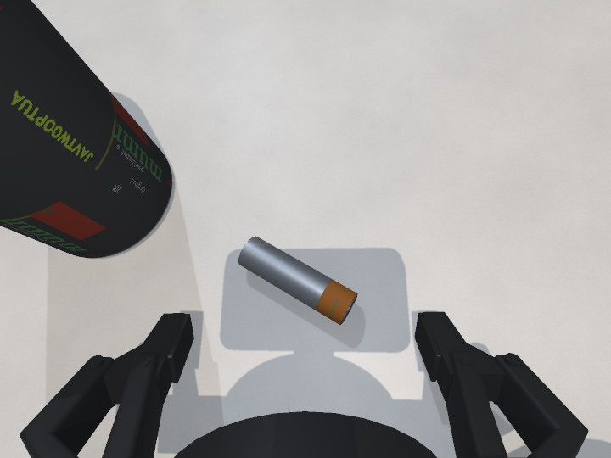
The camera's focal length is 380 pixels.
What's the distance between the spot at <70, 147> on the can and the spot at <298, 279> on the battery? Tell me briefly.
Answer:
About 9 cm.
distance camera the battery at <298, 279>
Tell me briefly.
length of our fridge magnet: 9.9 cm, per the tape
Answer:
Depth: 15.1 cm.
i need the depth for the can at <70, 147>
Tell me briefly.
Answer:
Its depth is about 11.9 cm.
